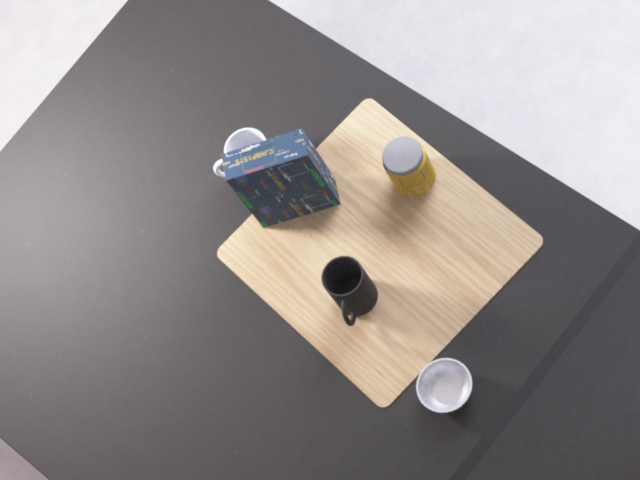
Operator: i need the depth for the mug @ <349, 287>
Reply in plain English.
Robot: Looks like 3.27 m.
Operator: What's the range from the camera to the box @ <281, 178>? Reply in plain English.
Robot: It's roughly 3.21 m from the lens.
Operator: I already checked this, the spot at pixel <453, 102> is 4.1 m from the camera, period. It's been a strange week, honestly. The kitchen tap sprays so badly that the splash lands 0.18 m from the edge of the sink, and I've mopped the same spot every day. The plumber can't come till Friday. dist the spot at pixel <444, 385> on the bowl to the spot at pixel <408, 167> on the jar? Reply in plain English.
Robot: Straight line: 0.41 m.
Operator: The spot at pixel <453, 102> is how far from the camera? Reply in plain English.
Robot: 4.1 m, as you mentioned.
